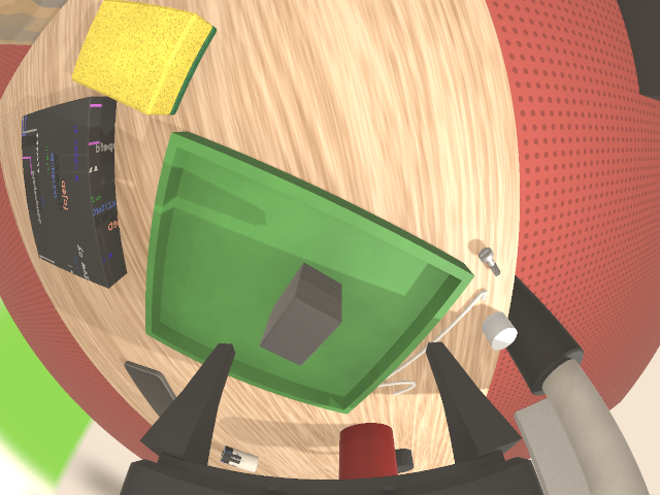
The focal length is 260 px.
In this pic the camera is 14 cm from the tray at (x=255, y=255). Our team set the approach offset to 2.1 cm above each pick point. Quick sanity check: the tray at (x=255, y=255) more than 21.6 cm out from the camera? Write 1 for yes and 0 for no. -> 0
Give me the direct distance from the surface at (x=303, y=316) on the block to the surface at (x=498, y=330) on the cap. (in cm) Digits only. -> 12.8
